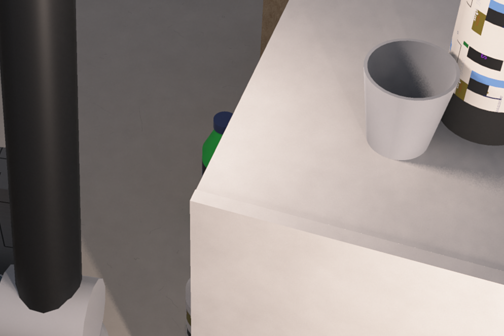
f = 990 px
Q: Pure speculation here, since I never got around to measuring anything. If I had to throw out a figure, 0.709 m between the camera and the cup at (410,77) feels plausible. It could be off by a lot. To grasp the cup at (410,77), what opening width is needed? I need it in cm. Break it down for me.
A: Distance from the camera ≈ 82.0 cm
Edges: (364, 79), (442, 115)
Span in pixels = √((442 - 364)² + (115 - 79)²) = 86 px
Physical span = distance from the camera × span in pixels / focal length = 82.0 × 86 / 990 = 7.1 cm
